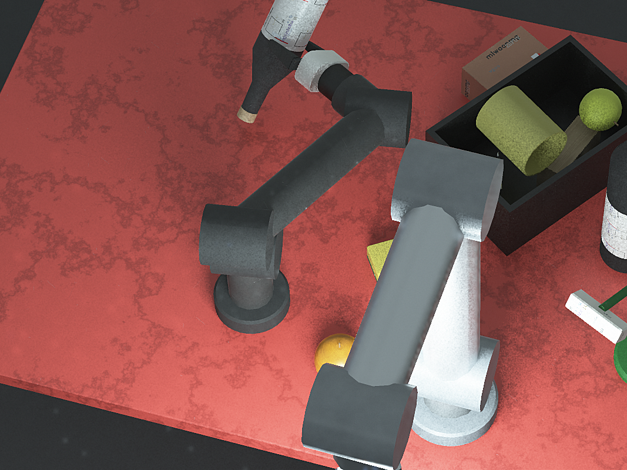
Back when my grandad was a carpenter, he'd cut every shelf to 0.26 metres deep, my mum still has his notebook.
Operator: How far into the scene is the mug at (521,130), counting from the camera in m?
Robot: Approx. 3.55 metres
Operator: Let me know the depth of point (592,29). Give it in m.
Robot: Approx. 4.87 metres
